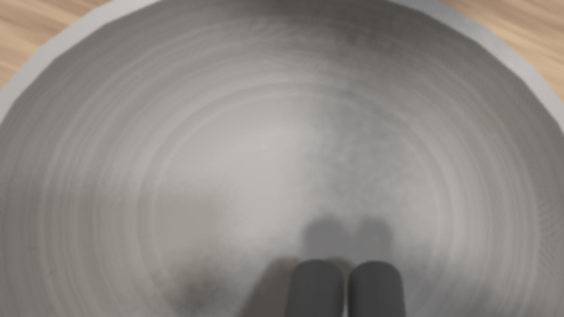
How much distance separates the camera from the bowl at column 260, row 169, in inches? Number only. 5.7
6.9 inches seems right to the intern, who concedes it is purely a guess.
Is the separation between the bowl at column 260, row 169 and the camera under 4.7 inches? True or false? false
